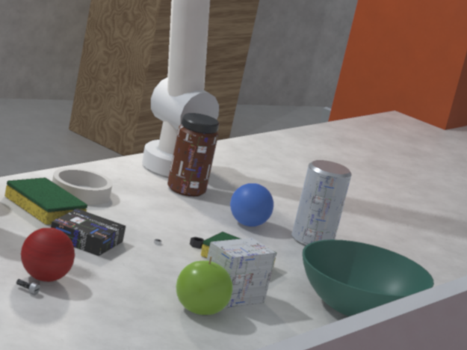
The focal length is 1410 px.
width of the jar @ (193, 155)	0.06 m
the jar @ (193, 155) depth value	2.21 m
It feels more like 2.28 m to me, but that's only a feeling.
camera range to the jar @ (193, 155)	2.21 m
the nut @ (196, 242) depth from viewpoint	2.03 m
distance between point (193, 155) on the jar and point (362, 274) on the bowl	0.36 m
